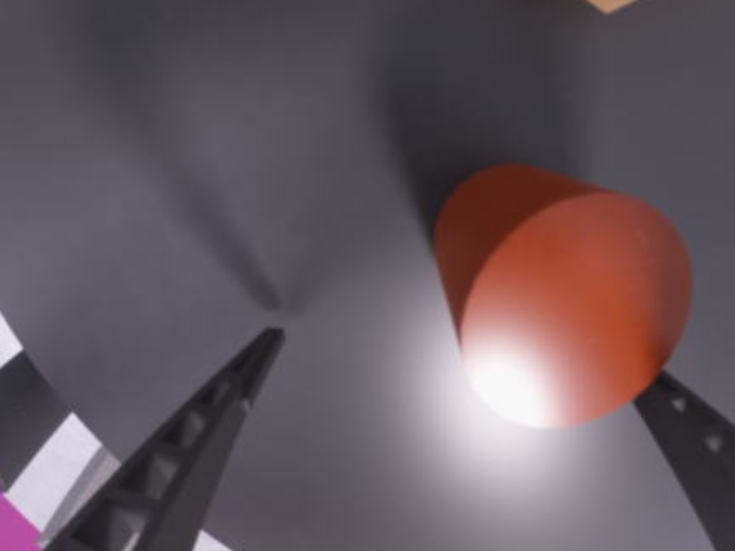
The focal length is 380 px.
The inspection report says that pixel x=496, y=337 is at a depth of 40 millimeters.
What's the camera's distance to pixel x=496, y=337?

40 millimeters

